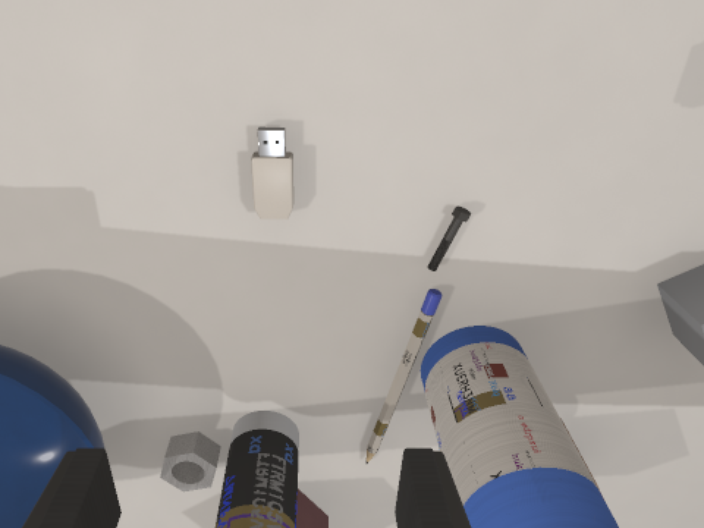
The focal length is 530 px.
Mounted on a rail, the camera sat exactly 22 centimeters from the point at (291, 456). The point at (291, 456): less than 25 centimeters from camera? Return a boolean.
true
